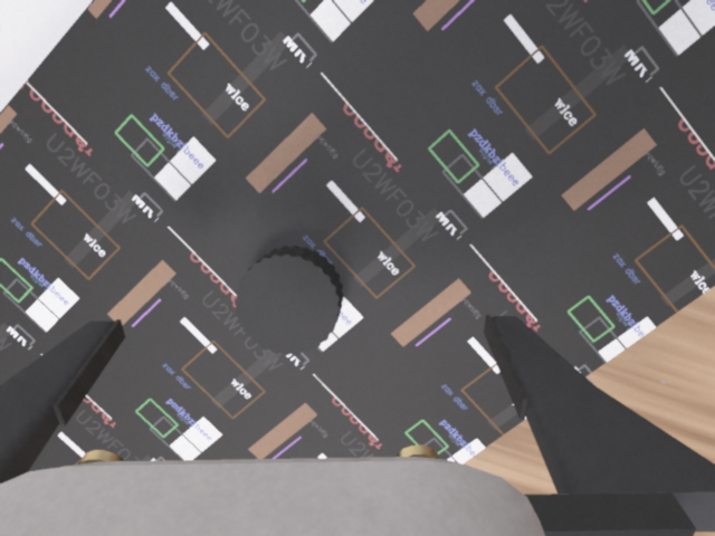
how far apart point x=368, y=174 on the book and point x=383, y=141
Looks like 10 mm.
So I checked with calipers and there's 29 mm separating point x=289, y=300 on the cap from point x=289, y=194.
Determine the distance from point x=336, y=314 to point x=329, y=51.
67 mm
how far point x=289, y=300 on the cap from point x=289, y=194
I get 29 mm.
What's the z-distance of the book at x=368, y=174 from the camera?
Depth: 131 mm.
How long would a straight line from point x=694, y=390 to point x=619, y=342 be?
Straight line: 38 mm.
